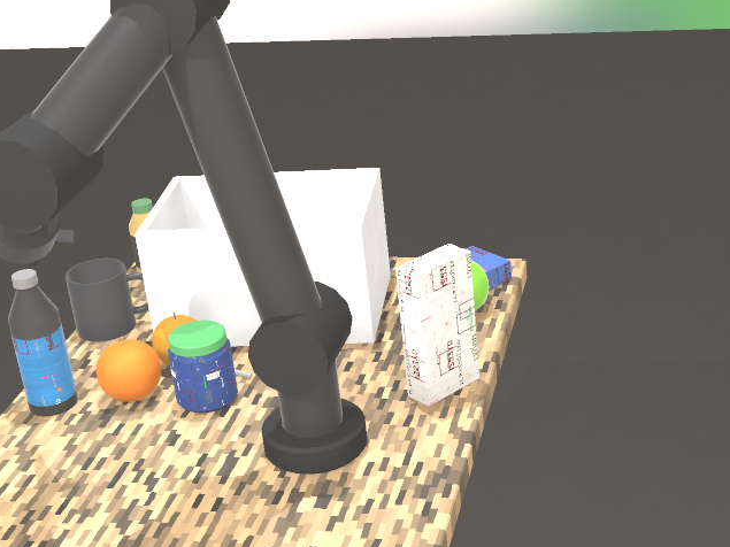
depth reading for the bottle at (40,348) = 5.4 feet.
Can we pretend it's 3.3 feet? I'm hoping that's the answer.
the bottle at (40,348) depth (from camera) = 5.4 feet.
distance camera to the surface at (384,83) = 19.1 feet.
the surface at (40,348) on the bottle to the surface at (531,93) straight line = 13.4 feet.
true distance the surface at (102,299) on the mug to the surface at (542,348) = 6.4 feet.
